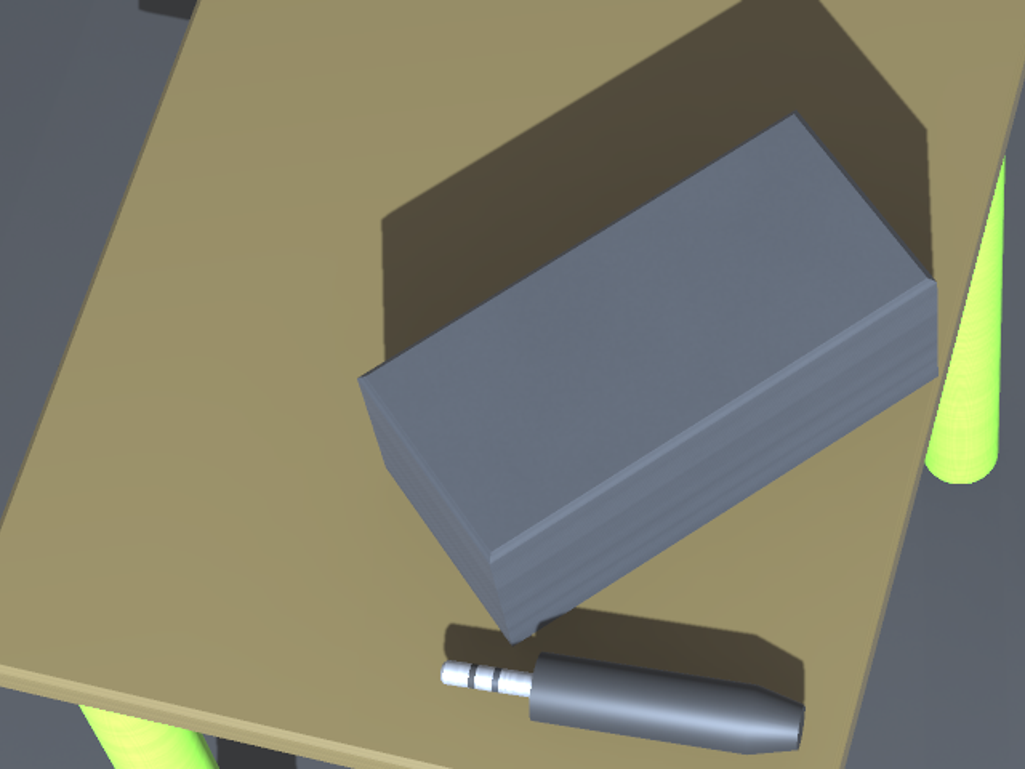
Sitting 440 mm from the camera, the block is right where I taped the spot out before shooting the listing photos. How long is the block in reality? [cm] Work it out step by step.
Depth ≈ 44.0 cm (from the question)
Edge pixels: (423, 520), (888, 224)
Apparent size = sqrt((888 - 423)^2 + (520 - 224)^2) = 551 px
Focal length ≈ 3650 px
True size = depth * apparent size / focal length = 44.0 * 551 / 3650 = 6.6 cm
